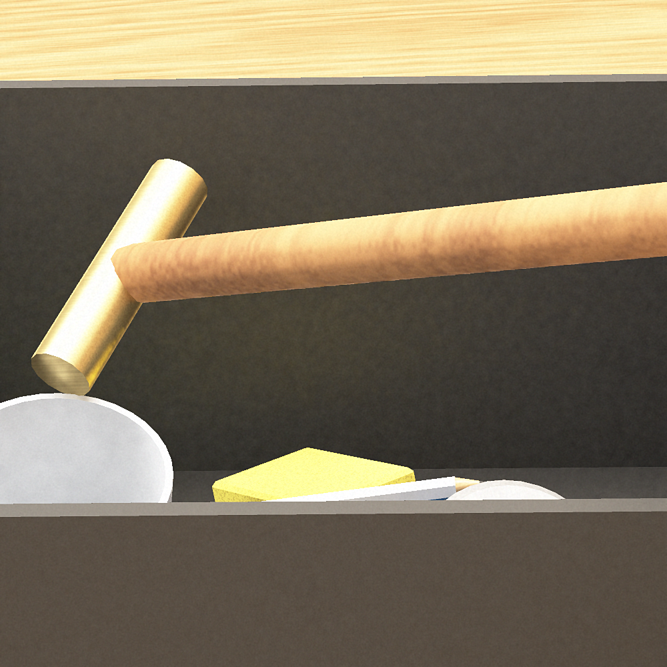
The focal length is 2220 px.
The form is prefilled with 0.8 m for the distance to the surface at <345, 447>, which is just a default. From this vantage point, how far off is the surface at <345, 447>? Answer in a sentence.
It's 1.093 m away.
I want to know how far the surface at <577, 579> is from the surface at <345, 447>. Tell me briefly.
About 0.35 m apart.
